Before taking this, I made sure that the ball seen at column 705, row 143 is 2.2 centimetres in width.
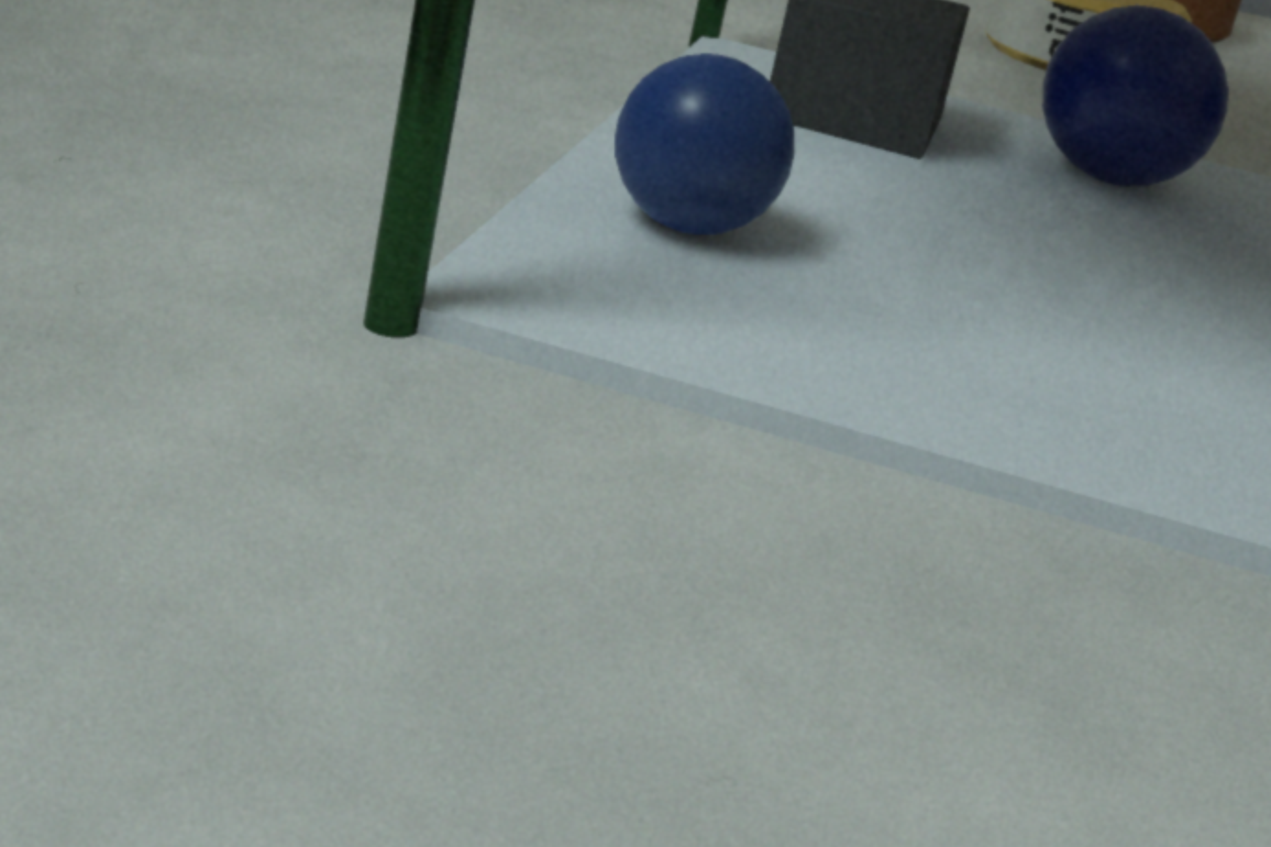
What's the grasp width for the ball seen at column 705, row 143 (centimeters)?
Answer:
2.2
